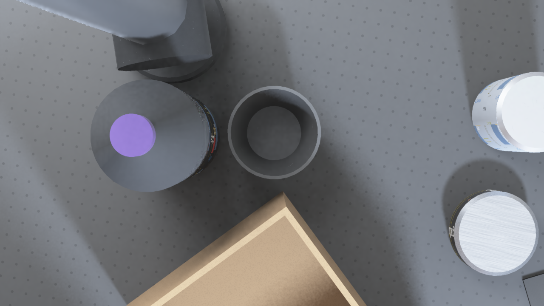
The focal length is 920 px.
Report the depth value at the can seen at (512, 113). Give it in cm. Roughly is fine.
84 cm
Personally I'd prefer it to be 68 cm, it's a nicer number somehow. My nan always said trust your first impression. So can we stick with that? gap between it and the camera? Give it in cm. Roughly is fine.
84 cm
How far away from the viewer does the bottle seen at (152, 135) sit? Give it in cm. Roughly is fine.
64 cm
